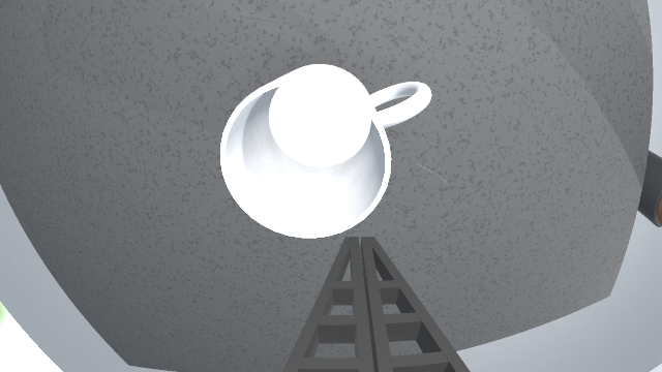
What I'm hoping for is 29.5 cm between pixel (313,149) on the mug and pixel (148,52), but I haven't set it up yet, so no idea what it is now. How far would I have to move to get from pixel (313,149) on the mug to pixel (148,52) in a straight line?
About 17.9 cm.
